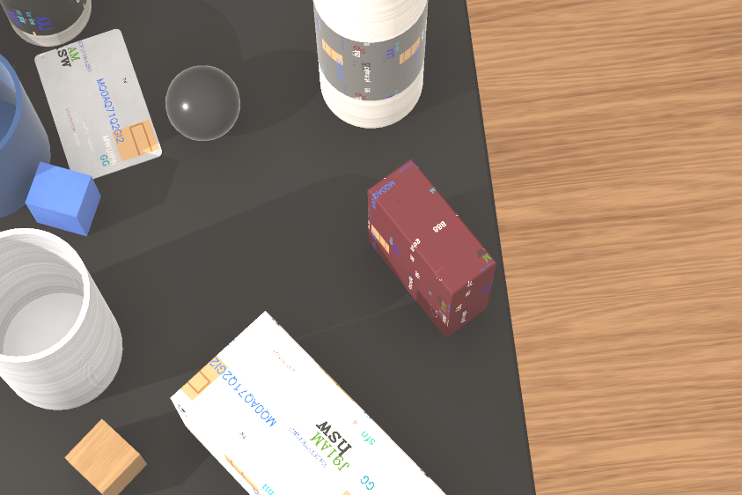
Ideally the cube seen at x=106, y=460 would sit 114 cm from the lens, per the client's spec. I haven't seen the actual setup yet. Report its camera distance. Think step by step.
Physical size ≈ 3.6 cm
Edges: (83, 438), (129, 482)
Apparent size = sqrt((129 - 83)^2 + (482 - 438)^2) = 64 px
Focal length ≈ 1650 px
Distance from the camera = focal length * physical size / apparent size = 1650 * 3.6 / 64 = 92.8 cm
